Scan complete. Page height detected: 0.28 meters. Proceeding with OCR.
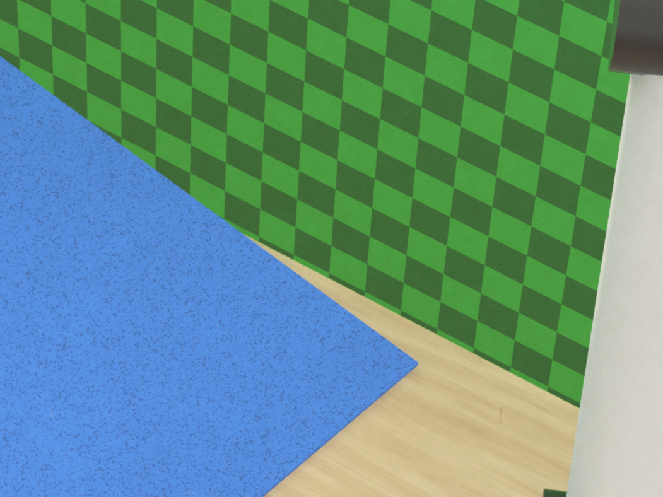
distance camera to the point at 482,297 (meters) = 2.5
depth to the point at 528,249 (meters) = 2.43
